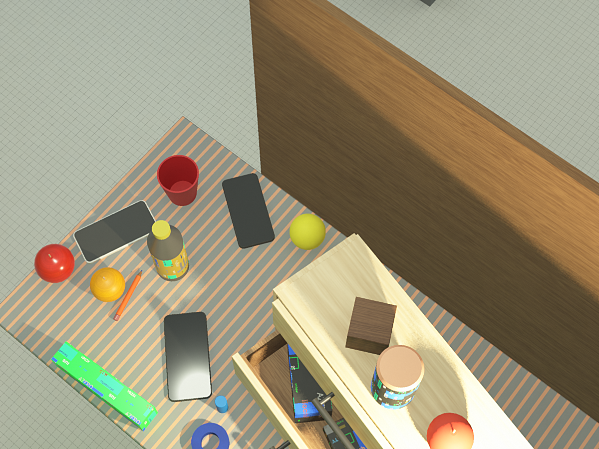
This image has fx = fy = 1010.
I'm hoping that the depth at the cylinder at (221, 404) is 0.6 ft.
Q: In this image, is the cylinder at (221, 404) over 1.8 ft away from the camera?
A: Yes
